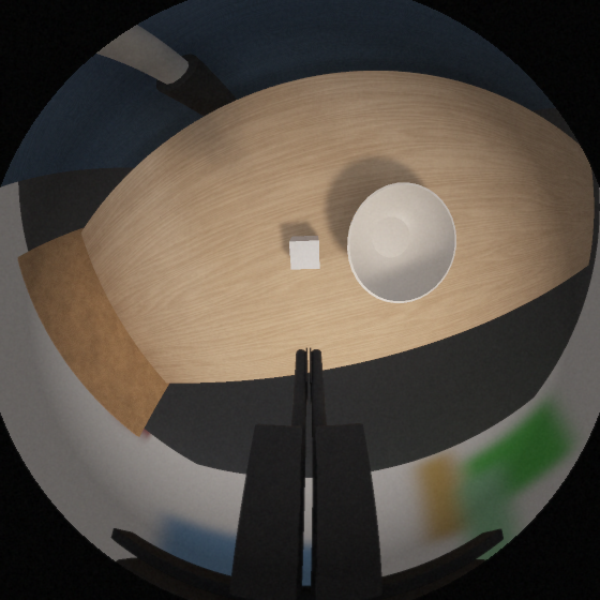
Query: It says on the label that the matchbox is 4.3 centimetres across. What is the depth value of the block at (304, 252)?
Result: 25.7 centimetres.
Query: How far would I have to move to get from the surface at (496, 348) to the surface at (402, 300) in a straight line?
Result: 191.8 centimetres.
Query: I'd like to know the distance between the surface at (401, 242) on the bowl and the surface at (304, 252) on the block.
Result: 15.4 centimetres.
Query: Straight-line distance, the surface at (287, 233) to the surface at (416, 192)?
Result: 19.1 centimetres.
